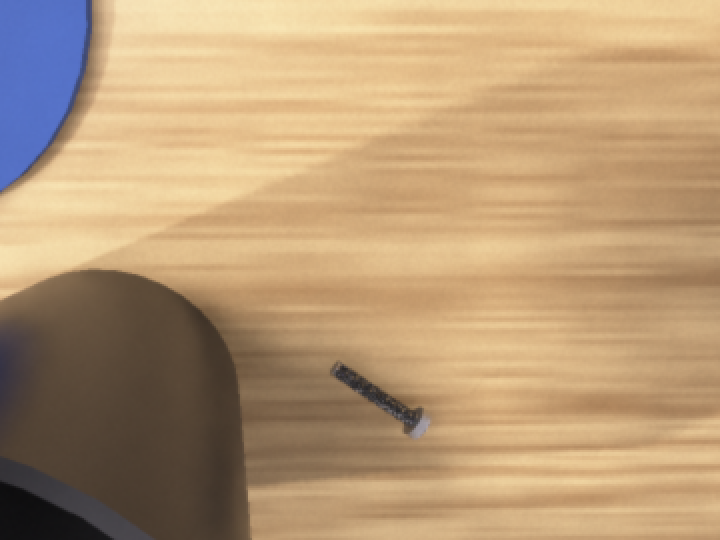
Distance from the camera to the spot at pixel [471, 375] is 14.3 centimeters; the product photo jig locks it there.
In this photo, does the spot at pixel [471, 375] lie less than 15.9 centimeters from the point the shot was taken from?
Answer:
Yes
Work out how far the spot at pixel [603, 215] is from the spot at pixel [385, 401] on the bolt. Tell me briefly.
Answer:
5.2 centimeters
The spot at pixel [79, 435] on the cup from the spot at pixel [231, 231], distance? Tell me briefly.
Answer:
6.7 centimeters
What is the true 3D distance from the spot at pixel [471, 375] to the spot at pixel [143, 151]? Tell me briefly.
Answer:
It comes to 7.4 centimeters.
